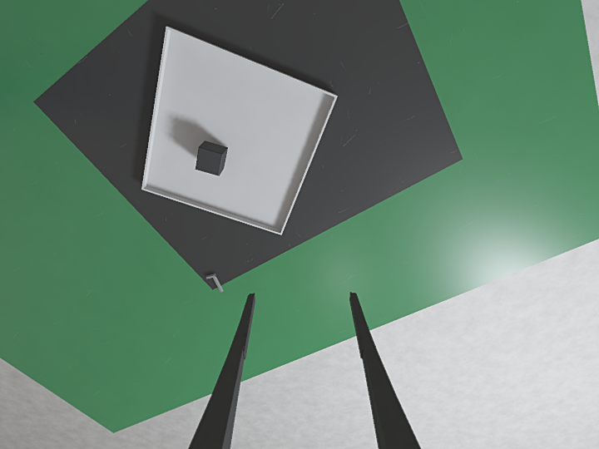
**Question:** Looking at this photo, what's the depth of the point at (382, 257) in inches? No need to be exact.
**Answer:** Looks like 19 inches.

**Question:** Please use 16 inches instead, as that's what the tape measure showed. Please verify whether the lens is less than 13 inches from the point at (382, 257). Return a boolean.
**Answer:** False

